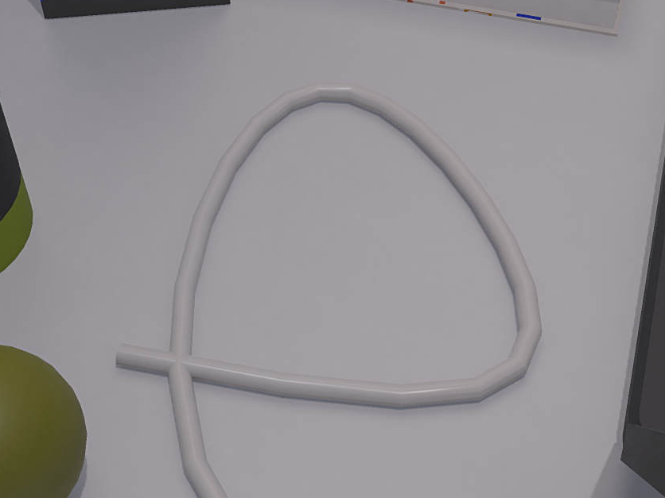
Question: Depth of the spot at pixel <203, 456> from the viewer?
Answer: 26.8 centimeters

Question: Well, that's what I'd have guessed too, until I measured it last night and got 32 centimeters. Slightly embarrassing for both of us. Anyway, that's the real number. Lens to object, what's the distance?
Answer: 32 centimeters

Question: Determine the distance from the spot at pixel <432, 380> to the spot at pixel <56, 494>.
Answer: 10.6 centimeters

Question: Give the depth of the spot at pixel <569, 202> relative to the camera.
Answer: 38.1 centimeters

